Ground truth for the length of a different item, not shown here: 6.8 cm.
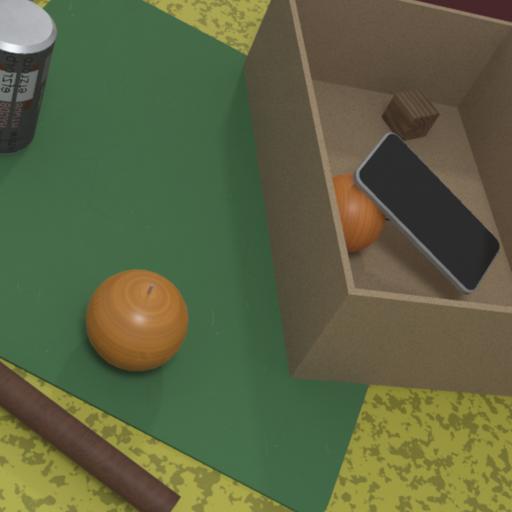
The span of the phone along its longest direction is 15 cm.
